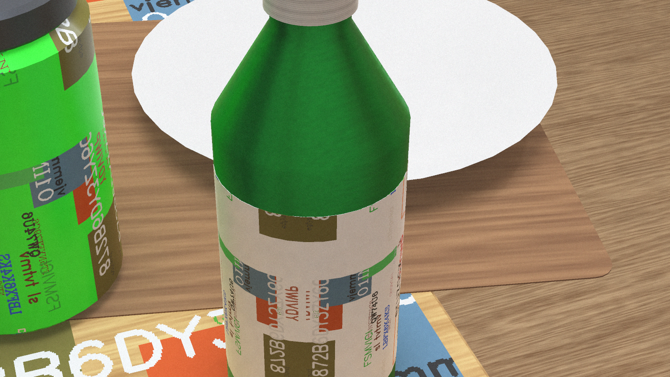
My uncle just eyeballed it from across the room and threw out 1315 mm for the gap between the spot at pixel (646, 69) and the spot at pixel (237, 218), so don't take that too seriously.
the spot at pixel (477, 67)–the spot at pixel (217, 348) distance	253 mm
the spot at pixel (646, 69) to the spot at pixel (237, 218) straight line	1742 mm
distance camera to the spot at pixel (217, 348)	448 mm
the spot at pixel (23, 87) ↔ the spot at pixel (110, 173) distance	78 mm
